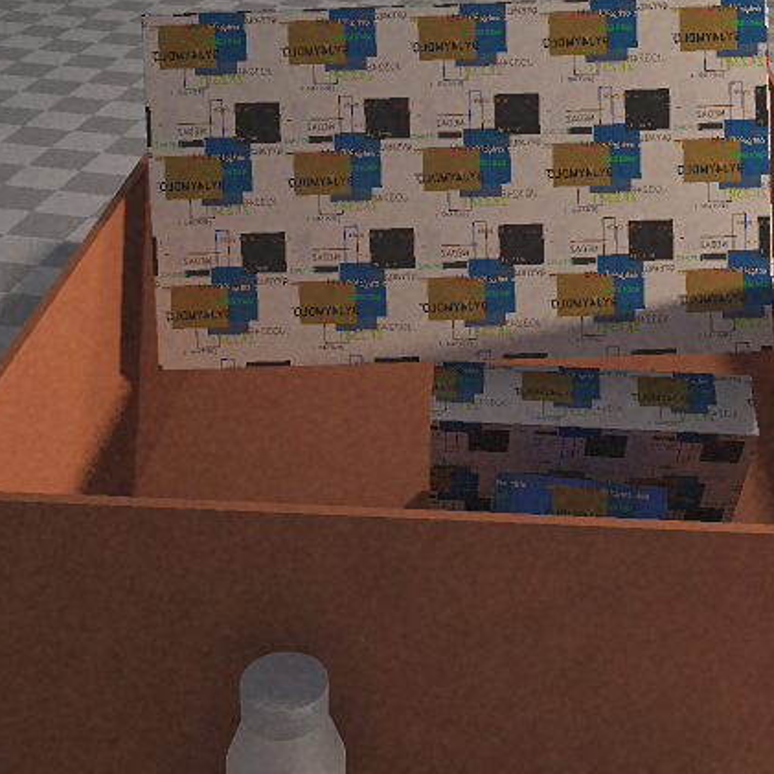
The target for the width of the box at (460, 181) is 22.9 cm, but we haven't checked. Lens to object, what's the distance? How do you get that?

Physical size ≈ 18.2 cm
Edges: (453, 3), (466, 360)
Size in pixels = √((466 - 453)² + (360 - 3)²) = 357 px
Focal length ≈ 1330 px
Depth = focal length × physical size / size in pixels = 1330 × 18.2 / 357 = 67.8 cm
